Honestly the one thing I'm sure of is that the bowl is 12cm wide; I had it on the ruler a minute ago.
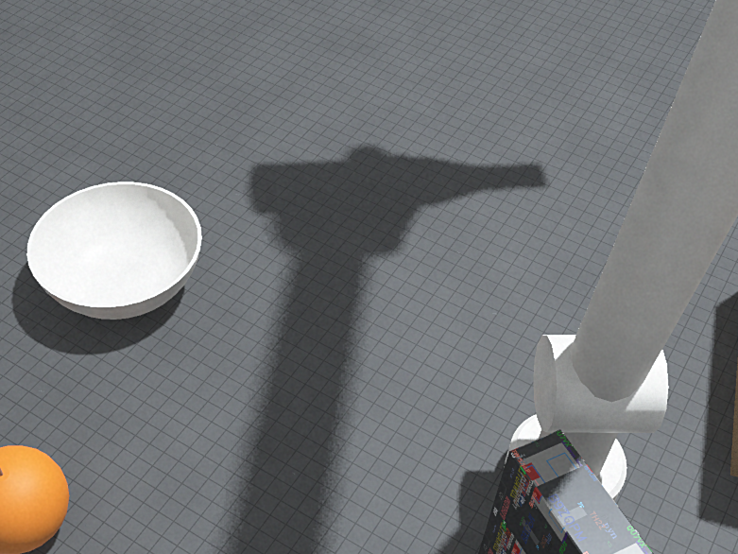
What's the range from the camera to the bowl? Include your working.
True size ≈ 12.0 cm (as stated)
Endpoints: (27, 250), (198, 250)
Size in the image = 198 - 27 = 171 px
Focal length ≈ 970 px
Depth = focal length × true size / size in the image = 970 × 12.0 / 171 = 68.1 cm
